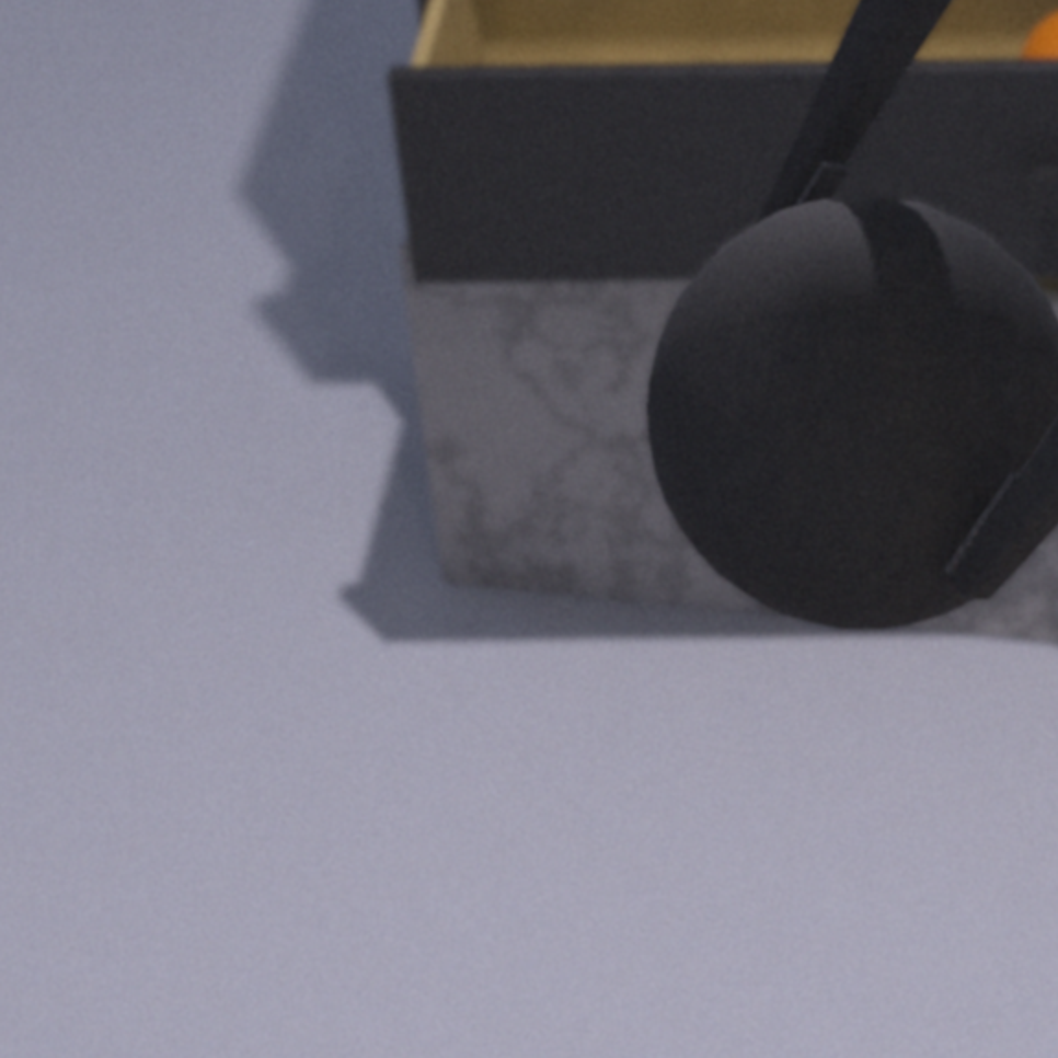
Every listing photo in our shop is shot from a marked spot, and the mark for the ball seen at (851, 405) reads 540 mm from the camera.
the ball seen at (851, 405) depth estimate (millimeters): 540
